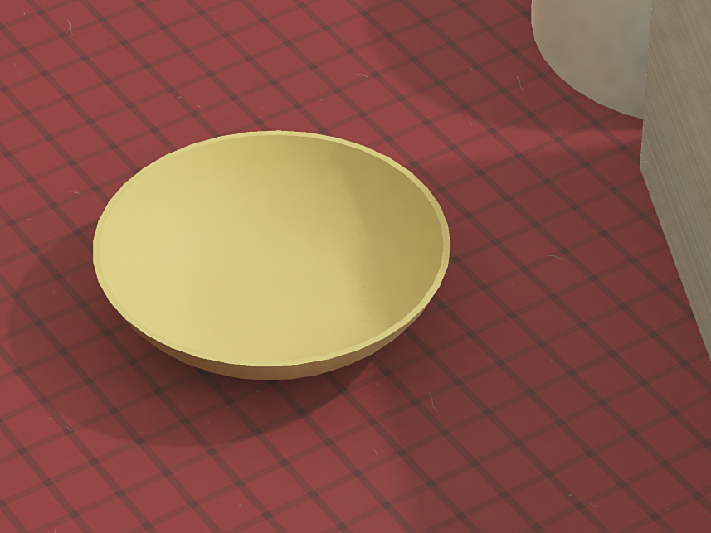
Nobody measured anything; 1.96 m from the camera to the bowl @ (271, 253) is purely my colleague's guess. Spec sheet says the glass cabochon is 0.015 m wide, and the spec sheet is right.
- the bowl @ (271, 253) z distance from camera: 1.41 m
